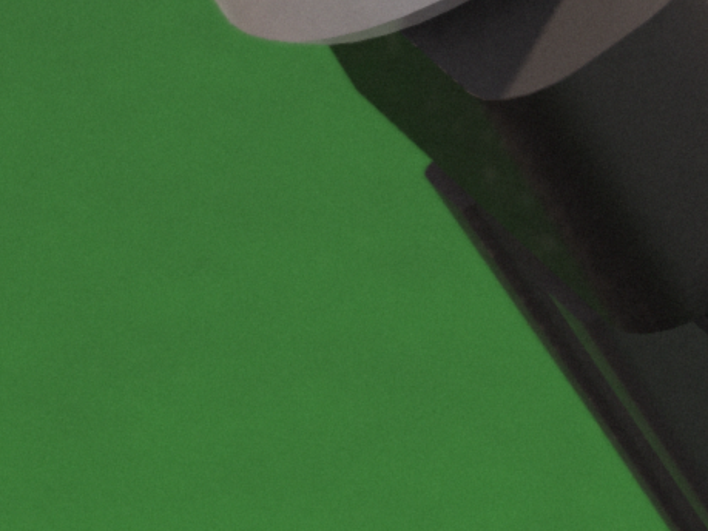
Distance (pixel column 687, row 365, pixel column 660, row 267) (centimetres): 3
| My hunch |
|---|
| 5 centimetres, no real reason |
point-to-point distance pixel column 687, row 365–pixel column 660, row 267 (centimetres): 3
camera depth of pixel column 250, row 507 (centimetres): 266
